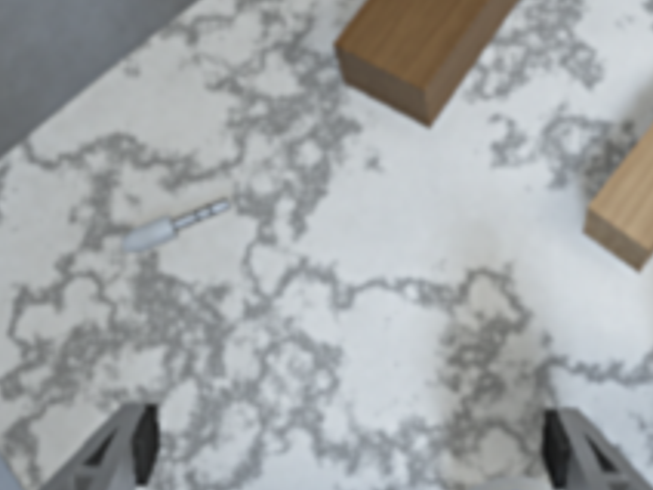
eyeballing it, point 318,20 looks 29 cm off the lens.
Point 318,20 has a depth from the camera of 52 cm.
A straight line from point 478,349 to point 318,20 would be 20 cm long.
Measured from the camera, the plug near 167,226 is 47 cm away.
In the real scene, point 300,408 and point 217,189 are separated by 12 cm, point to point.
